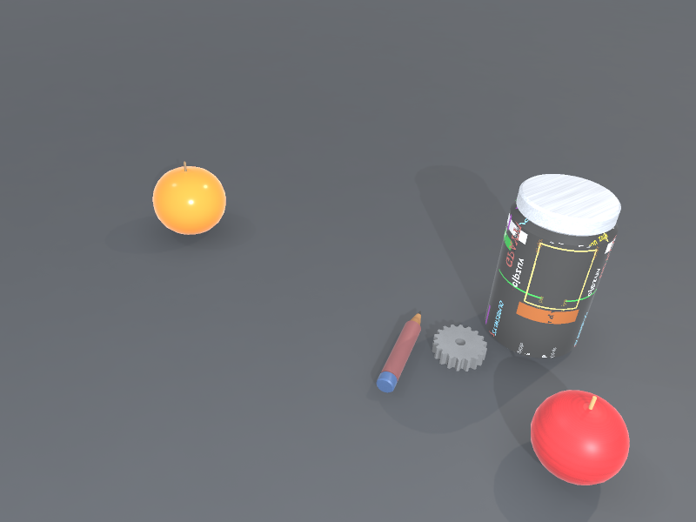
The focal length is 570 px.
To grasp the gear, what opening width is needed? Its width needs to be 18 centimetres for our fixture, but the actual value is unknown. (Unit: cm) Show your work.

Depth ~ 47.2 cm
Endpoints: (433, 341), (485, 354)
Size in the image = sqrt((485 - 433)**2 + (354 - 341)**2) = 54 px
True size = depth * size in the image / focal length = 47.2 * 54 / 570 = 4.5 cm
